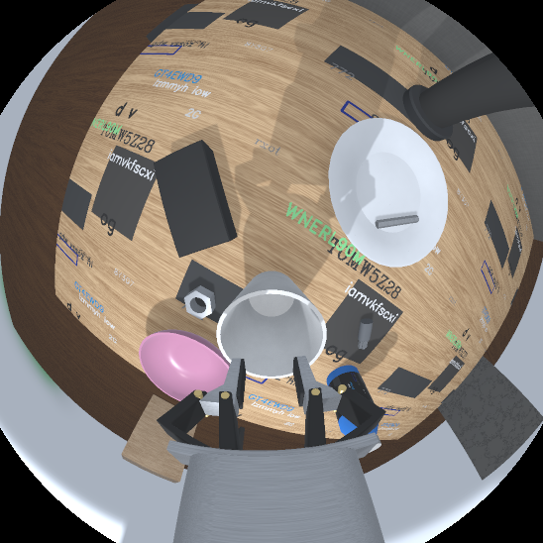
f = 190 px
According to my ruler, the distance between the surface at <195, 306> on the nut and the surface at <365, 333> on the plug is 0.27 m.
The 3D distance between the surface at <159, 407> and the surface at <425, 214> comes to 2.56 m.
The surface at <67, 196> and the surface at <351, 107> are 0.55 m apart.
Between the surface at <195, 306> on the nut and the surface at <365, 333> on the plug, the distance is 0.27 m.
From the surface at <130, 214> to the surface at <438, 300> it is 0.58 m.
